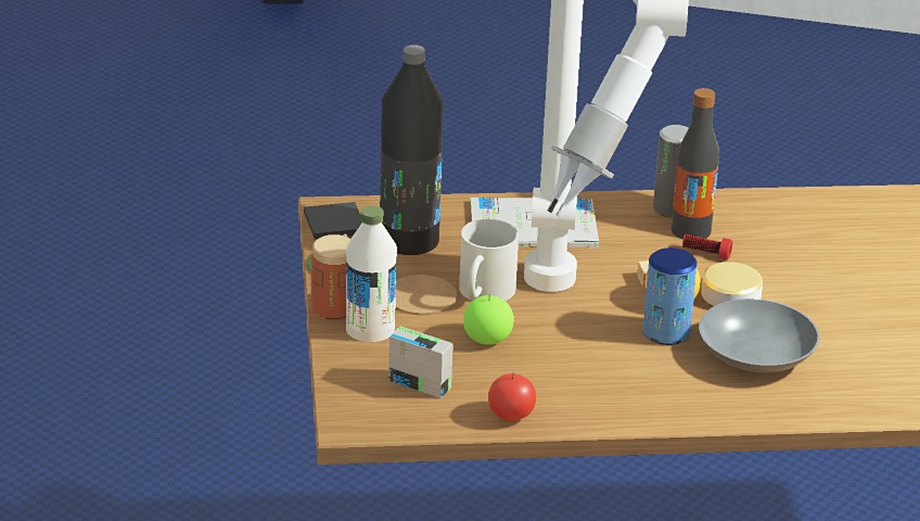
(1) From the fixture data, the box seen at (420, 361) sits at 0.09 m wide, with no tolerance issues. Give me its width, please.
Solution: 0.09 m.
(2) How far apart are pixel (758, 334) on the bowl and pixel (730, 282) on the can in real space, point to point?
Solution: 0.1 m.
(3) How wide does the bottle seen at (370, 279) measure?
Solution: 0.07 m.
